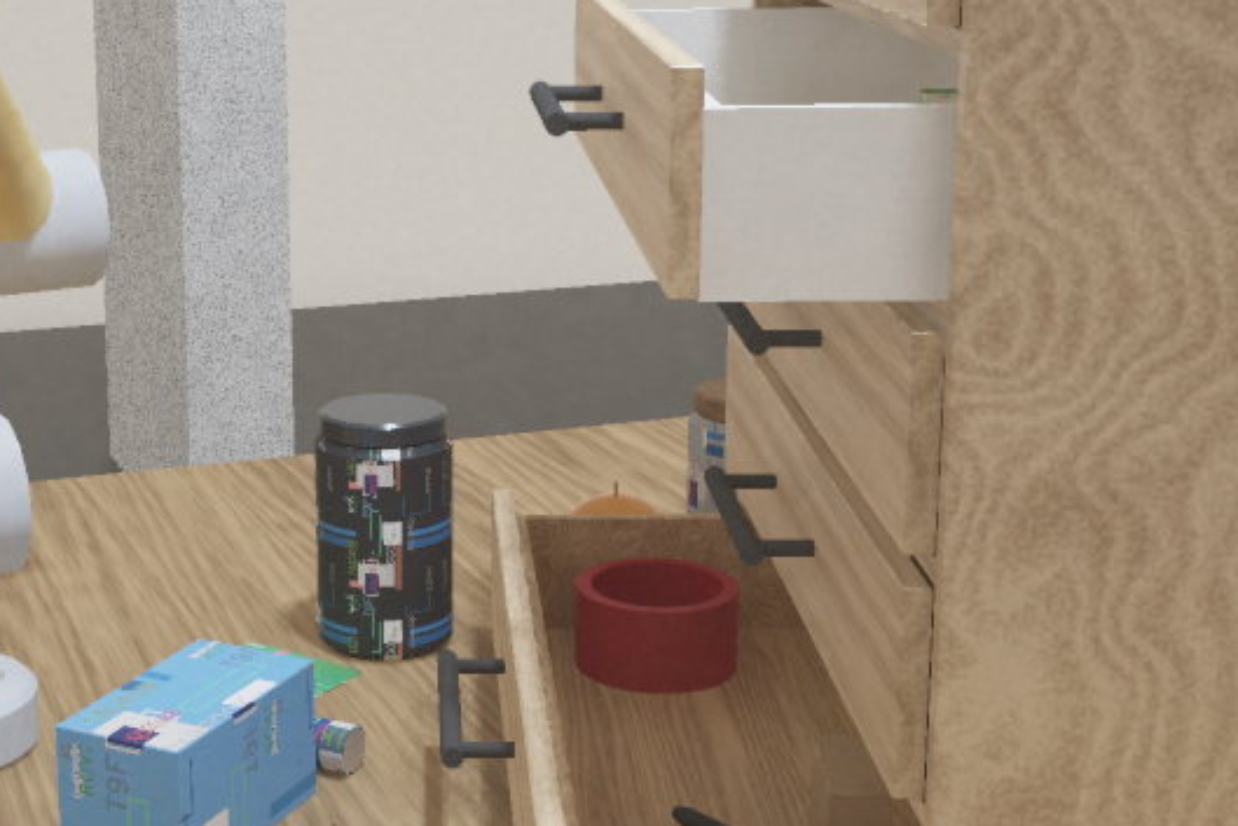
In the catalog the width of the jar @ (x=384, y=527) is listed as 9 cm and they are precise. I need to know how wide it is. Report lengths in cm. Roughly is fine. 9 cm
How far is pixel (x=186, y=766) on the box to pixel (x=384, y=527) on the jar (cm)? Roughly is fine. 34 cm
